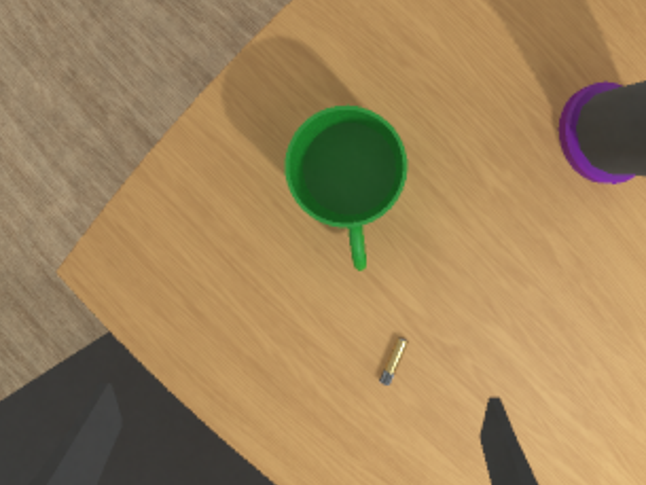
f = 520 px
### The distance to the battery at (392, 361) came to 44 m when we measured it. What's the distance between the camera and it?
44 m can't be right. It looks like about 44.2 centimetres.

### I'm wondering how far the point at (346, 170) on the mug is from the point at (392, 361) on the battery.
16.9 centimetres

